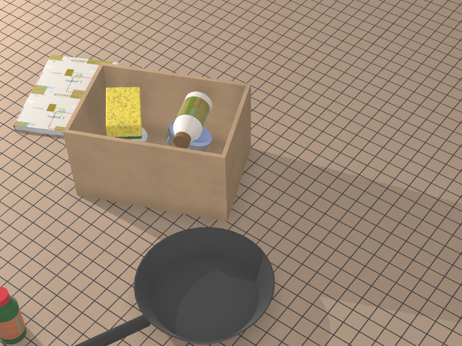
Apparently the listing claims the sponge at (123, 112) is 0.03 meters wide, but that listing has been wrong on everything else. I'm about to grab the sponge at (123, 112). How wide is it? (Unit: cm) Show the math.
Distance ≈ 159.5 cm
Endpoints: (106, 112), (140, 112)
Size in pixels = 140 - 106 = 34 px
Focal length ≈ 860 px
True size = distance * size in pixels / focal length = 159.5 * 34 / 860 = 6.3 cm
